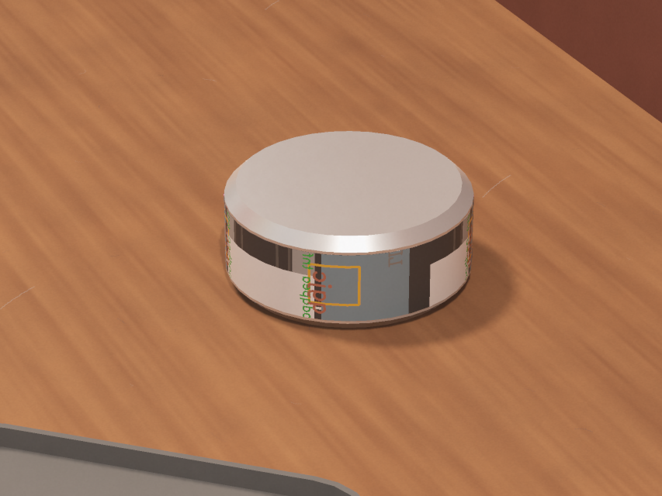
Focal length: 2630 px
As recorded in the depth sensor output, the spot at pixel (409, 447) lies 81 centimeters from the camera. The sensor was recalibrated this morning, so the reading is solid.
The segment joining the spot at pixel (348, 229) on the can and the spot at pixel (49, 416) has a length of 11.7 centimeters.
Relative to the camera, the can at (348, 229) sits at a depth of 86 centimeters.
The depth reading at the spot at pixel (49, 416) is 82.5 centimeters.
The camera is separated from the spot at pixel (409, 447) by 81 centimeters.
